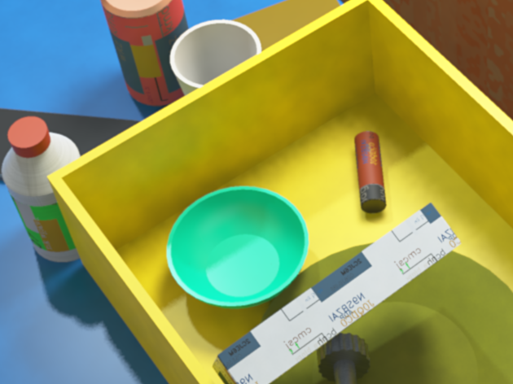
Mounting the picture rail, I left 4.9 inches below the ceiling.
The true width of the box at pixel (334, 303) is 1.4 inches.
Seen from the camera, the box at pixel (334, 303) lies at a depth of 35.7 inches.
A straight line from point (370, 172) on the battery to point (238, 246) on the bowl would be 4.8 inches long.
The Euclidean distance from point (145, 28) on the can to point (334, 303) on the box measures 13 inches.
